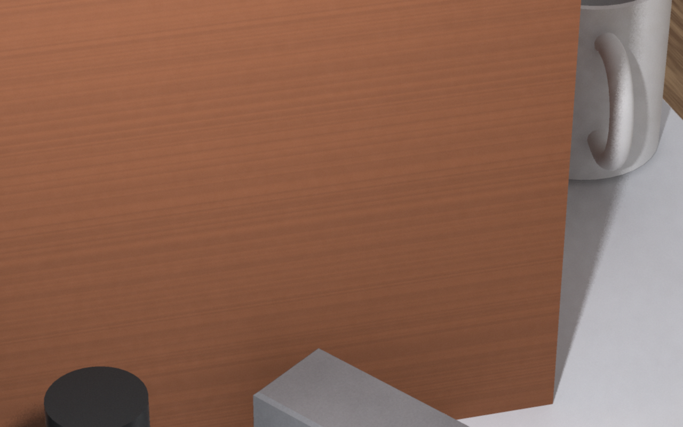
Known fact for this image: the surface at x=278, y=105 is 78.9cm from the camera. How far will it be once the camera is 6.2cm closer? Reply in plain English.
It works out to 72.7cm.
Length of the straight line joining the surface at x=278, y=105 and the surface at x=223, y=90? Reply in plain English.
A straight line from the surface at x=278, y=105 to the surface at x=223, y=90 would be 2.1cm long.
